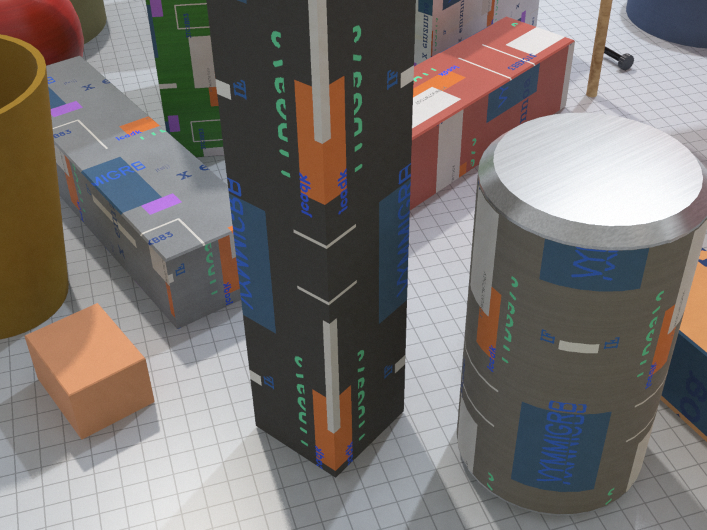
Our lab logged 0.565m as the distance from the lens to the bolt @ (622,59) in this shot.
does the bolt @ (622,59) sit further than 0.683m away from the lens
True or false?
false
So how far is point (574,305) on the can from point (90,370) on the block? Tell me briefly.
I get 0.18m.
